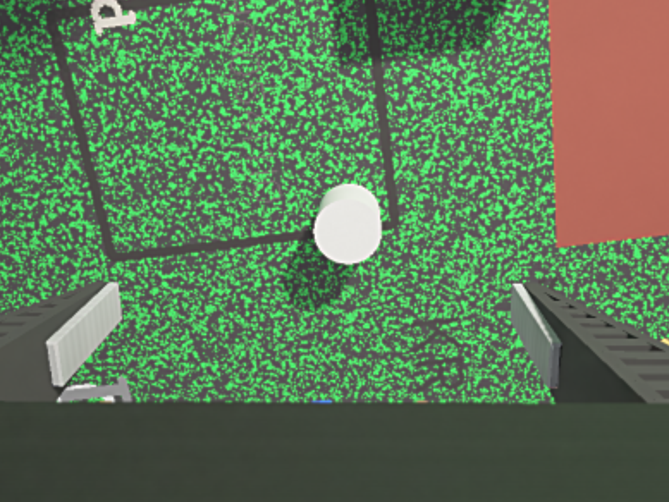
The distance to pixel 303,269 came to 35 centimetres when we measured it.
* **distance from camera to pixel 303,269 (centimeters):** 35
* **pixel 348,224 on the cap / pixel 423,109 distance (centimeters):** 7
